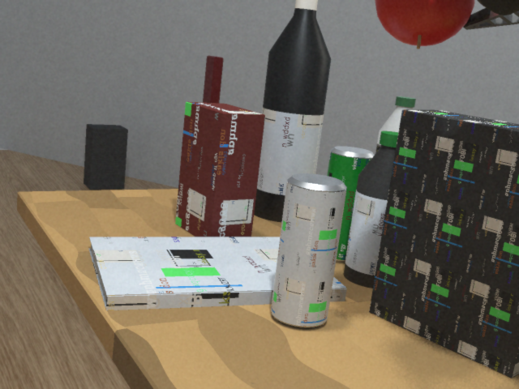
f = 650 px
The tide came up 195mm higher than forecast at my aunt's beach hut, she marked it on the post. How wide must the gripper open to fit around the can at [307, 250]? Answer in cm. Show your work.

Distance: about 57.3 cm
Endpoints: (279, 248), (335, 255)
Span in pixels = sqrt((335 - 279)^2 + (255 - 248)^2) = 56 px
Real span = distance * span in pixels / focal length = 57.3 * 56 / 650 = 4.9 cm
